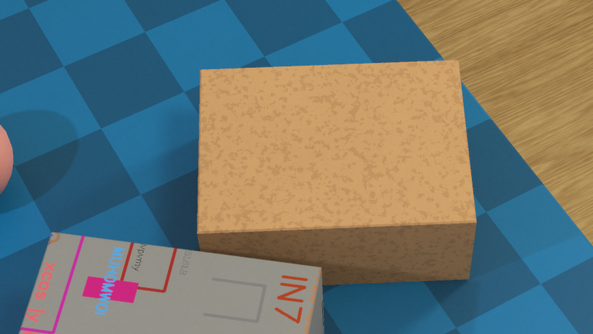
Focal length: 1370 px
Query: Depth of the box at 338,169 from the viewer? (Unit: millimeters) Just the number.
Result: 668
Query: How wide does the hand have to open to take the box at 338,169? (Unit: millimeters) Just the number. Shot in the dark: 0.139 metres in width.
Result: 132
